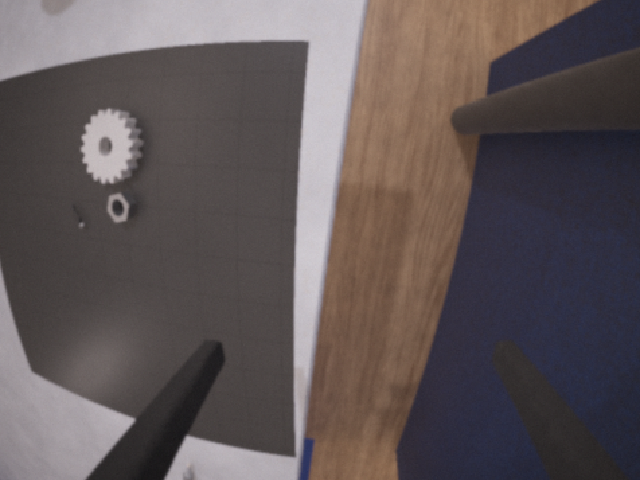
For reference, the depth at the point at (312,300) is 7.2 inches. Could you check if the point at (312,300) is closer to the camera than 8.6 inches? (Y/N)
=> Y
